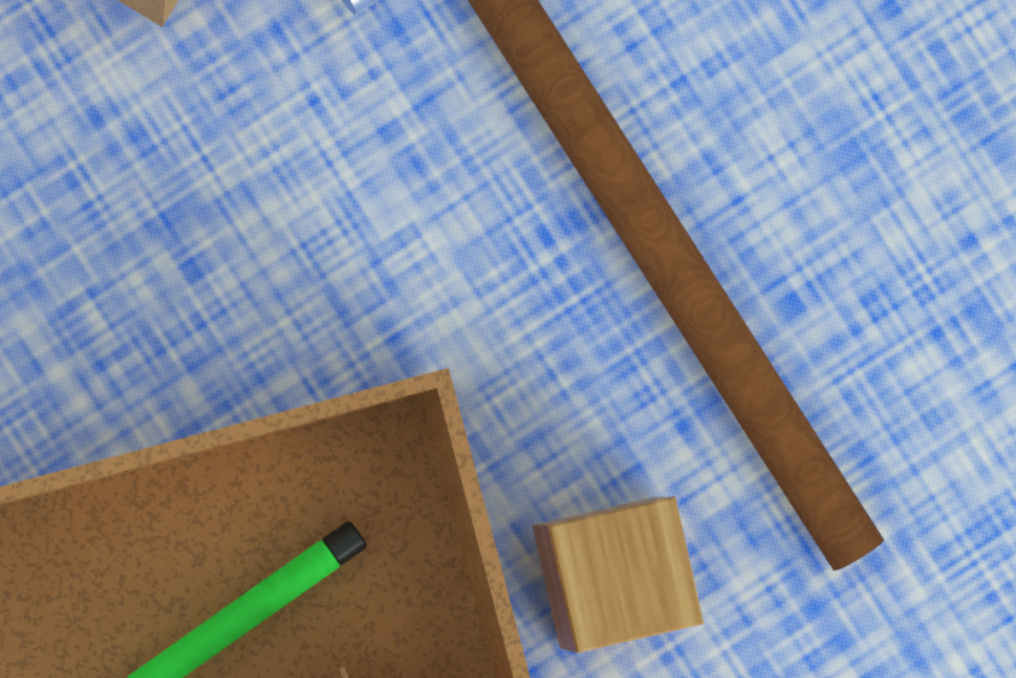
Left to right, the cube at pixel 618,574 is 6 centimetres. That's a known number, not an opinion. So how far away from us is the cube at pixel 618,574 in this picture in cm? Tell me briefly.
144 centimetres from the camera.
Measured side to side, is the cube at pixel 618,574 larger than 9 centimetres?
no
